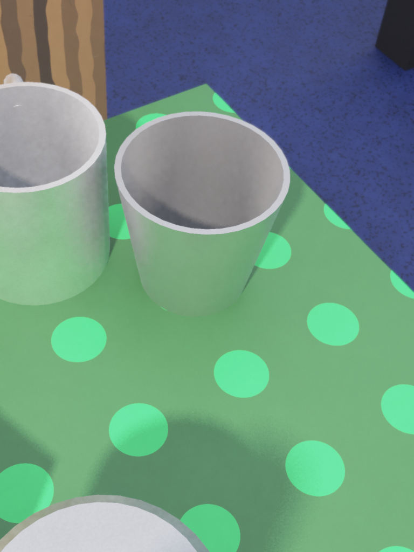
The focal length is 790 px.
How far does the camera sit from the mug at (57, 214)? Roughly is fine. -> 36 centimeters.
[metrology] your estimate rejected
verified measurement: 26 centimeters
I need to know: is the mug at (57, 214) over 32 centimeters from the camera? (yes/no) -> No.
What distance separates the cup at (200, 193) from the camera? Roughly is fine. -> 30 centimeters.
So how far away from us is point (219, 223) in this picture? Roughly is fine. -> 31 centimeters.
